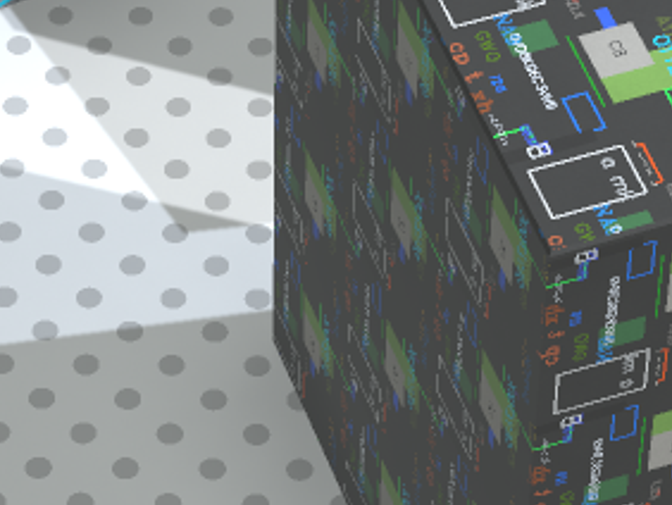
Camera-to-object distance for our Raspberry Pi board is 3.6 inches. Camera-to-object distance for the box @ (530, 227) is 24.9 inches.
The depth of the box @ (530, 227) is 24.9 inches.
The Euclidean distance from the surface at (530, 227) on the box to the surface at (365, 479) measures 5.8 inches.
